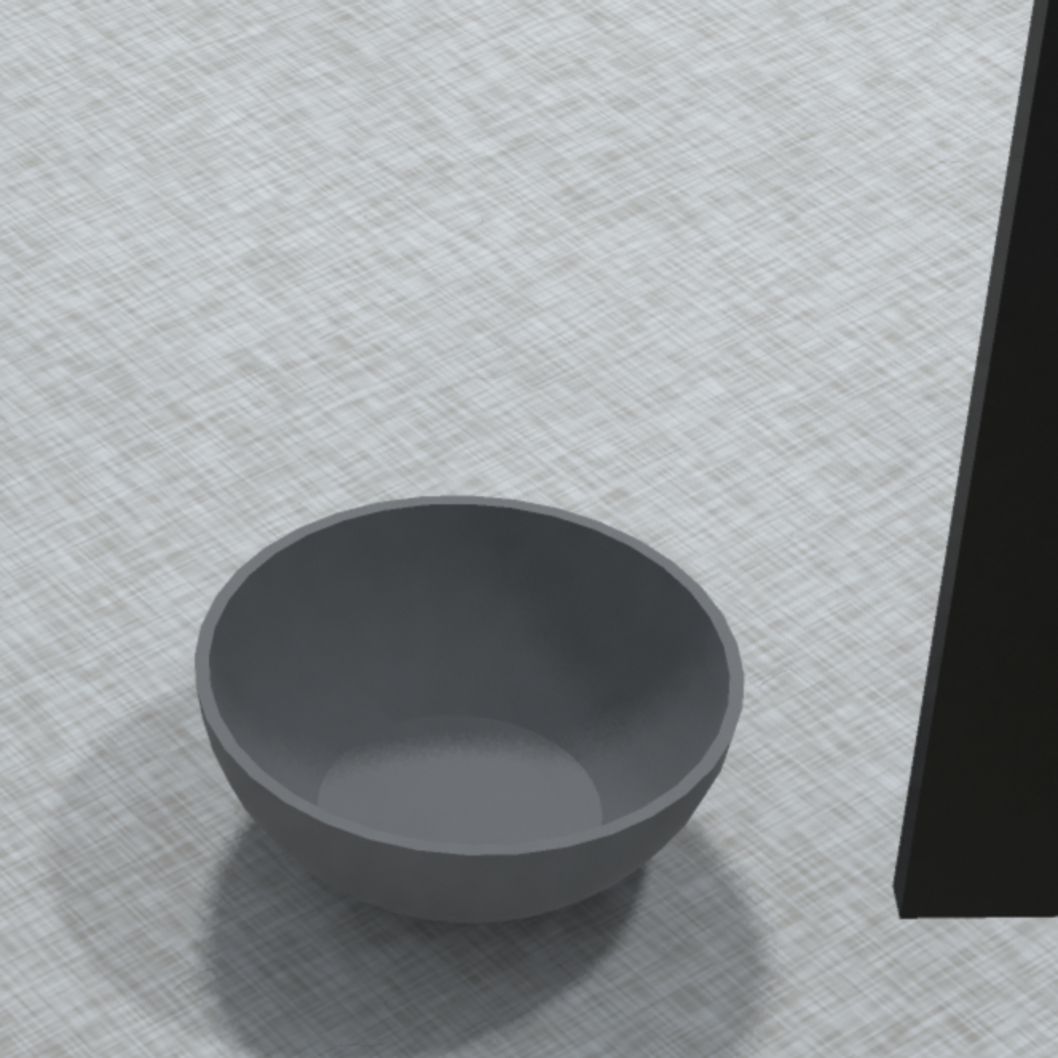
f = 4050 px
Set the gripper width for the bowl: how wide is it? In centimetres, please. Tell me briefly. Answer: Something like 11.1 cm.
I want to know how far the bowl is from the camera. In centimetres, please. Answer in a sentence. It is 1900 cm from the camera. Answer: 1900 cm can't be right. It looks like about 89.2 cm.
